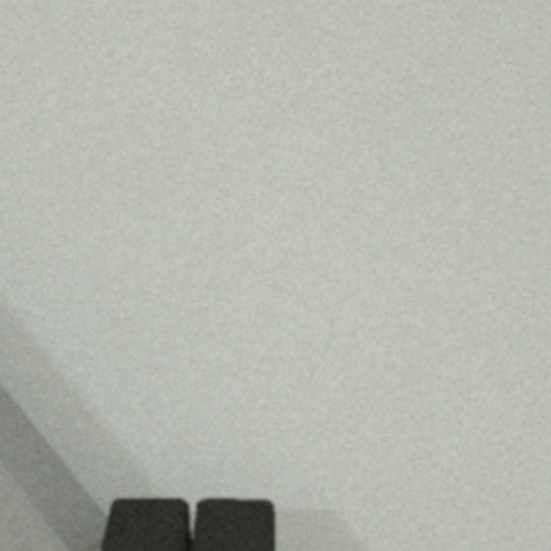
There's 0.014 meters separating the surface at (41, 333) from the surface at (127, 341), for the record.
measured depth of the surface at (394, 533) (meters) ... 0.123
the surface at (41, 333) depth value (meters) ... 0.133
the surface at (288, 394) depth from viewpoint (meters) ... 0.128
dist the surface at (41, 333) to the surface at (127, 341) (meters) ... 0.014
